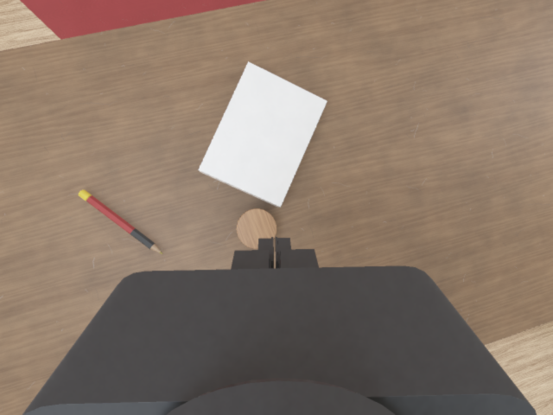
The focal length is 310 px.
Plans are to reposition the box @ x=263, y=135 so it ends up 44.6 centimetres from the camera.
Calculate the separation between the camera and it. 38.2 centimetres
